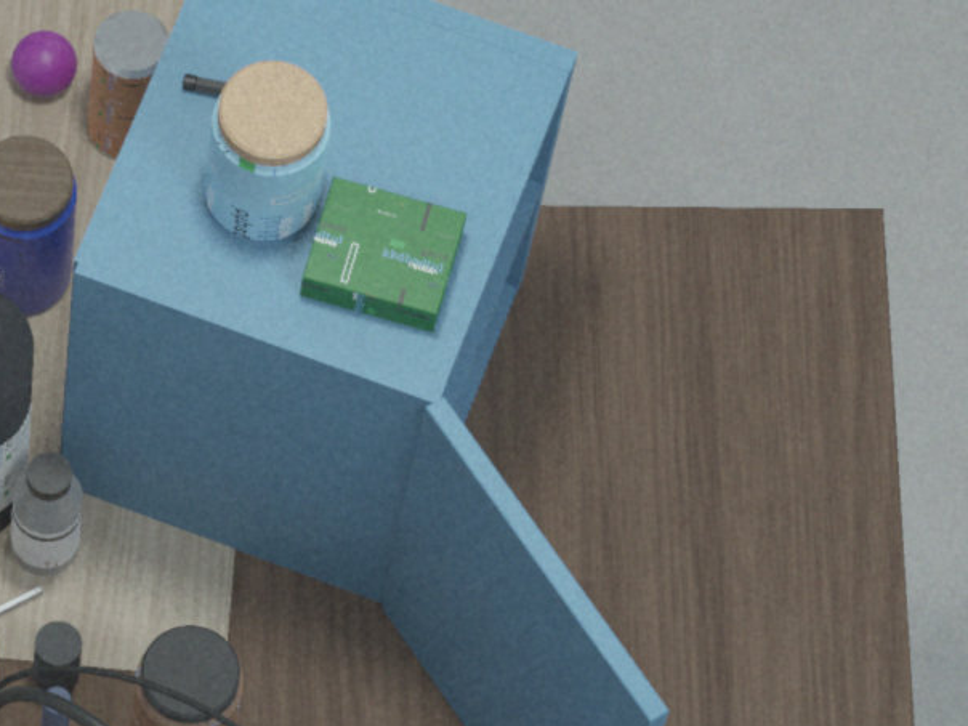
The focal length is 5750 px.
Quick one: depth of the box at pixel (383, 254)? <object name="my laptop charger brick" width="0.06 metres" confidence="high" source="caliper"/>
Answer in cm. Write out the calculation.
True size ≈ 8.7 cm
Endpoints: (315, 235), (449, 272)
Size in pixels = √((449 − 315)² + (272 − 235)²) = 139 px
Distance from the camera = focal length × true size ÷ size in pixels = 5750 × 8.7 ÷ 139 = 359.9 cm
